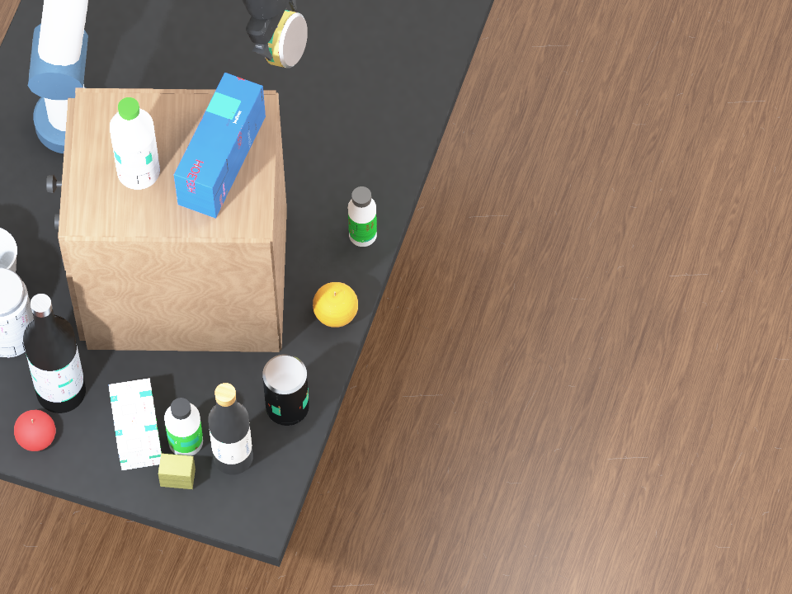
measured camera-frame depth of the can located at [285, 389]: 488 centimeters
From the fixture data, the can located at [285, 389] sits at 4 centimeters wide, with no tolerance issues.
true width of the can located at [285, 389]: 4 centimeters
